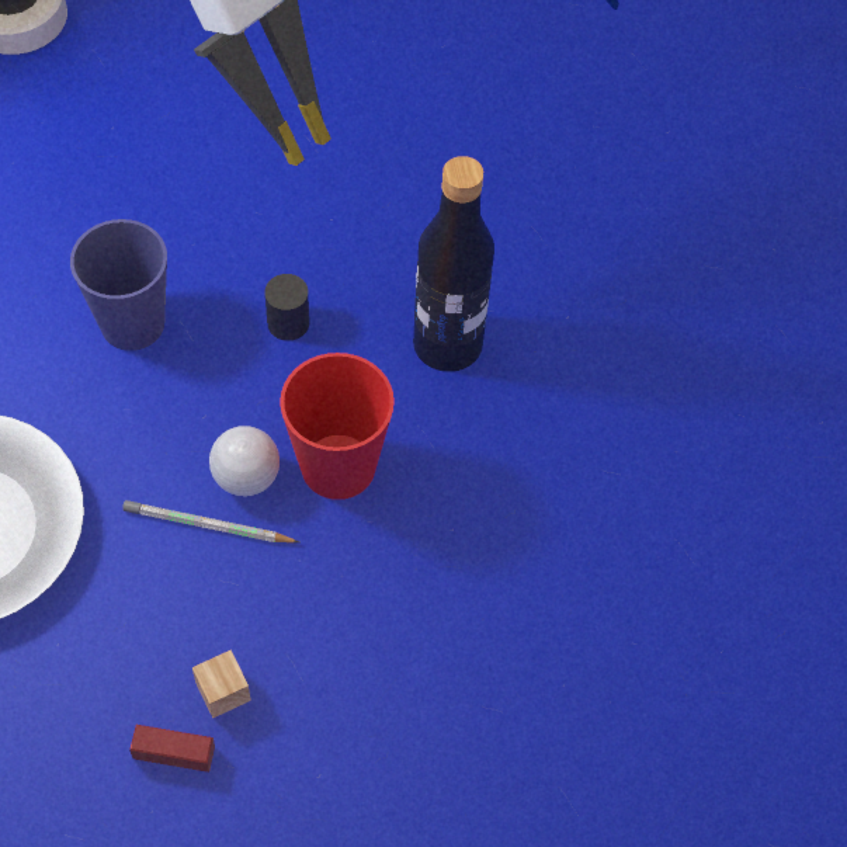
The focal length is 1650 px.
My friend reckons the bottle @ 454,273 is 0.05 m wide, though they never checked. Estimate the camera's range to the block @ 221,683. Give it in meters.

1.24 m

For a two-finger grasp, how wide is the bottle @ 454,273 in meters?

0.06 m

